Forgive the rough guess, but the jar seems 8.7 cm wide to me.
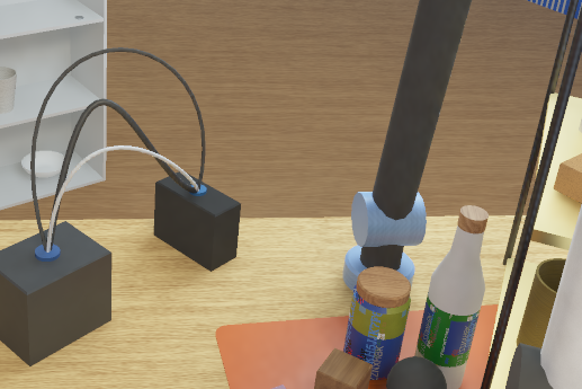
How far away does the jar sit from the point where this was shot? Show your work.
True size ~ 6.3 cm
Endpoints: (349, 317), (404, 328)
Size in pixels = sqrt((404 - 349)**2 + (328 - 317)**2) = 56 px
Focal length ~ 870 px
Distance from the camera = focal length * true size / size in pixels = 870 * 6.3 / 56 = 97.9 cm
